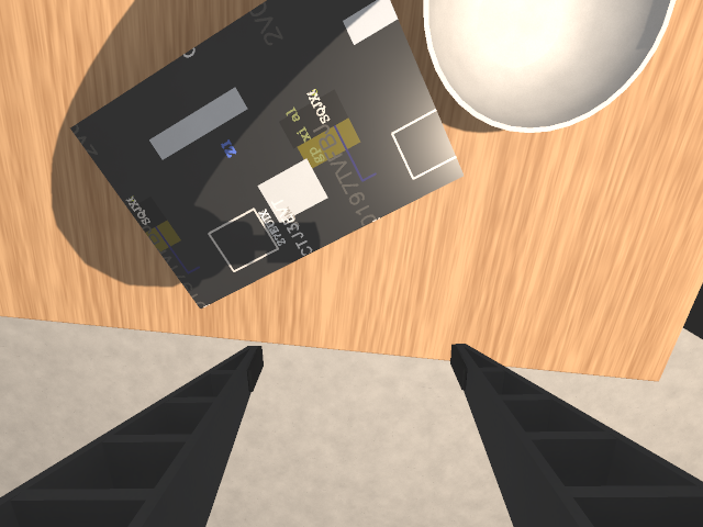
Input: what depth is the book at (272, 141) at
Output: 25.8 centimetres
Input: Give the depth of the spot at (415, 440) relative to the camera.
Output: 120.4 centimetres
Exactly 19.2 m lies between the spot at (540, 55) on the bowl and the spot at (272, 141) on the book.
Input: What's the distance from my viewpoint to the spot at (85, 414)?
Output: 119.2 centimetres
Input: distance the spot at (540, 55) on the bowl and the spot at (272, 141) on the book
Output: I think there's been a mix-up: it looks like 19.2 centimetres, not 19.2 m.
